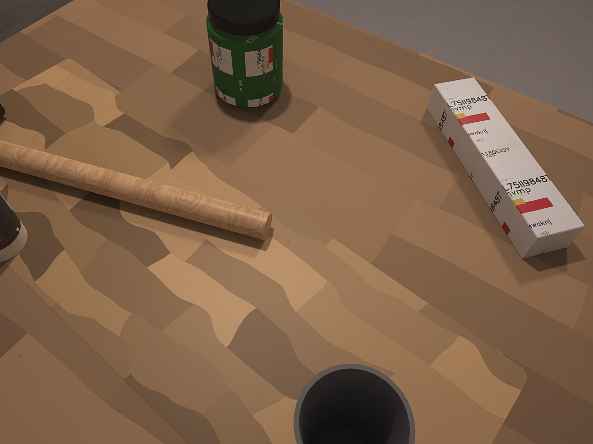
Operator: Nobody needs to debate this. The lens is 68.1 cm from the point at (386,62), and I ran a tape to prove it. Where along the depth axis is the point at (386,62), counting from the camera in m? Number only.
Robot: 0.681
